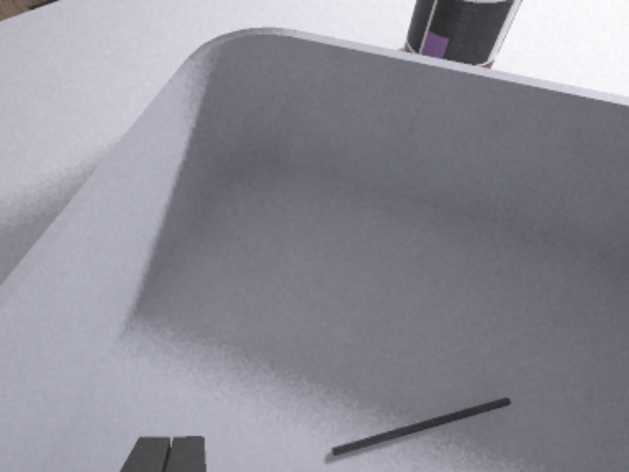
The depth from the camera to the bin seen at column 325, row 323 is 8.1 in.
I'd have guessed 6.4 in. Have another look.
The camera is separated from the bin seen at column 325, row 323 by 8.1 in.
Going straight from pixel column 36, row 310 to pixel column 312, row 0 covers 12.9 in.
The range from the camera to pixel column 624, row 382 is 8 in.
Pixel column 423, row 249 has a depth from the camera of 9.3 in.
